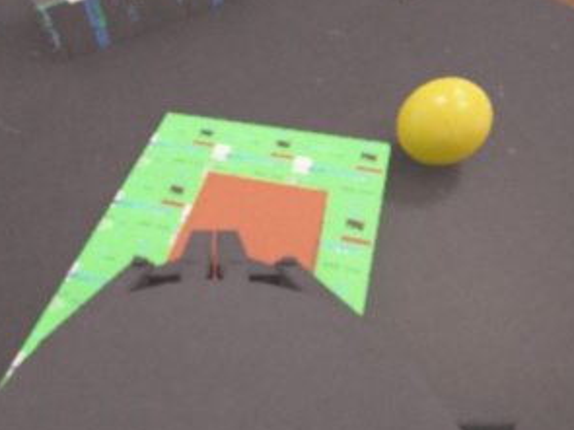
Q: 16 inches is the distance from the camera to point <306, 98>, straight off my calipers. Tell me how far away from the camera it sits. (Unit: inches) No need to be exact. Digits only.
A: 16
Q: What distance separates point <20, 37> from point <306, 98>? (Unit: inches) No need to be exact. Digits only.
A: 15
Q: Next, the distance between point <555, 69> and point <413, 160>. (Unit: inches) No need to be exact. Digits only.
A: 7
